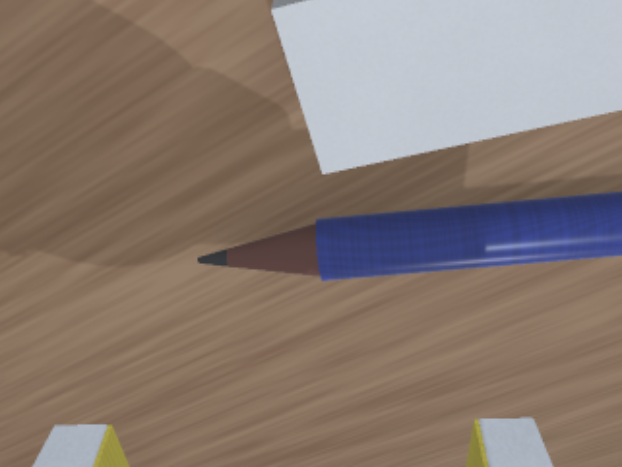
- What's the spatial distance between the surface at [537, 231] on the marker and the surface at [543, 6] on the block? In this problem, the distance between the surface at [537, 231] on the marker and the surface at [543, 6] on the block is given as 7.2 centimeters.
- 7.2 centimeters
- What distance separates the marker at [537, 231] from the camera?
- 16 centimeters
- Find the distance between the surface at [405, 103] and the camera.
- 11.6 centimeters
